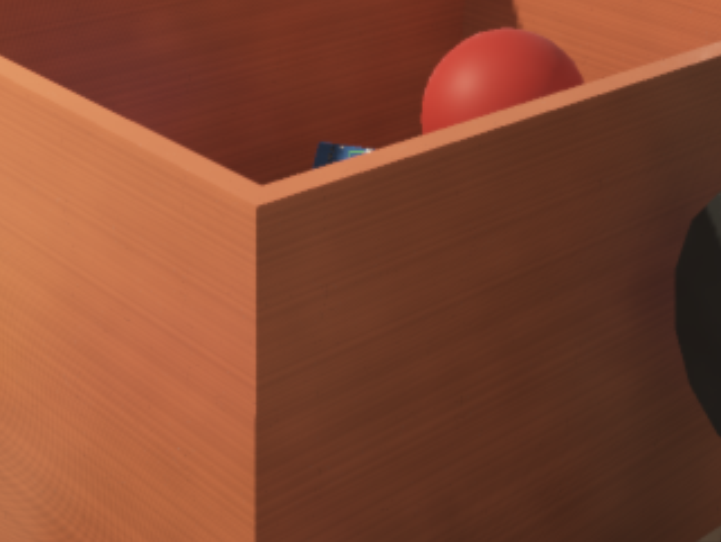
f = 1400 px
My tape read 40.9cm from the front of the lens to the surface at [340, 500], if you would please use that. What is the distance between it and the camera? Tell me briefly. The distance between the lens and the surface at [340, 500] is 40.9cm.
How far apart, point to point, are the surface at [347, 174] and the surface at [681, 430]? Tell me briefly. The vector from the surface at [347, 174] to the surface at [681, 430] has a length of 24.1cm.
